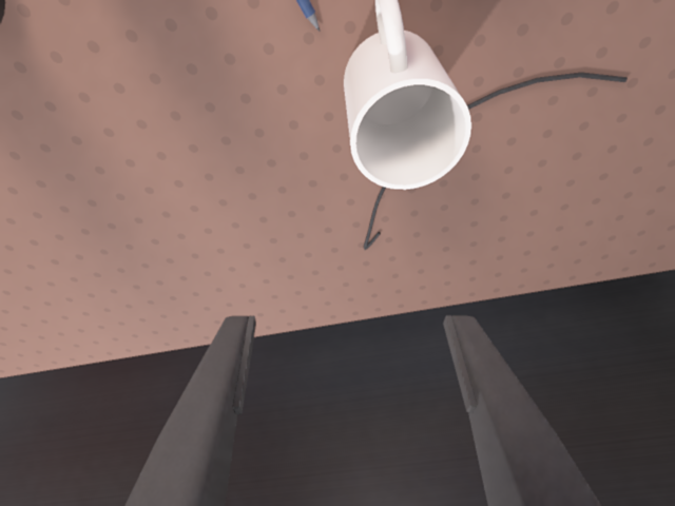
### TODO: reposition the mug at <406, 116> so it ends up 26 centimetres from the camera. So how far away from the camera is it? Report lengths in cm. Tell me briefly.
31.7 centimetres.

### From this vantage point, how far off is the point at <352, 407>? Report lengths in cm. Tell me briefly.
Roughly 63.3 centimetres from the viewpoint.

